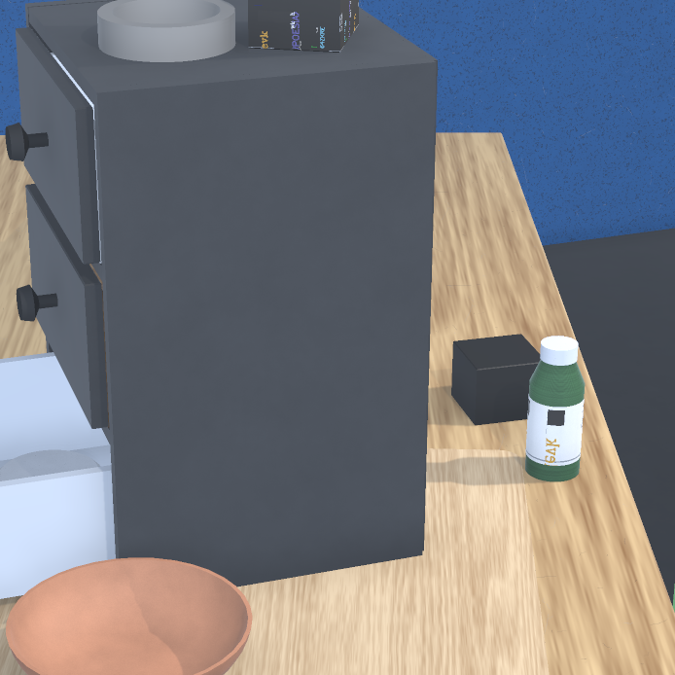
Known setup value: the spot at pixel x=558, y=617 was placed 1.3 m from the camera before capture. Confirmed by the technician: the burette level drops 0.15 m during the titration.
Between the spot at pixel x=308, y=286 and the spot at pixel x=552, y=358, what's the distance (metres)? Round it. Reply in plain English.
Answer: I get 0.3 m.
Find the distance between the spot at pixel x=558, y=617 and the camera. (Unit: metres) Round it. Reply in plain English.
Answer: It's 1.3 m away.
